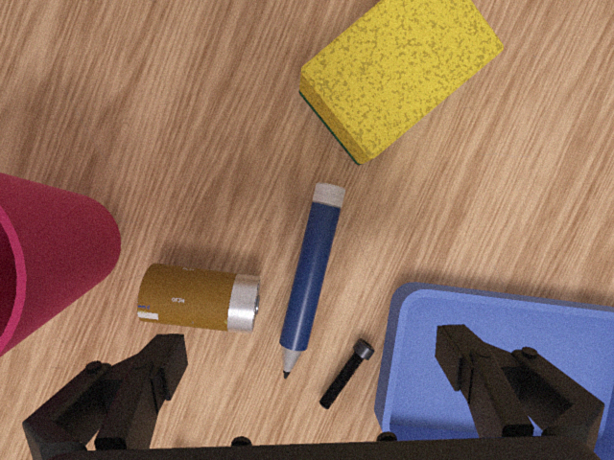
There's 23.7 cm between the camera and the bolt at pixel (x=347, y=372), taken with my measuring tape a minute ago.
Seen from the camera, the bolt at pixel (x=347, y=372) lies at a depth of 23.7 cm.
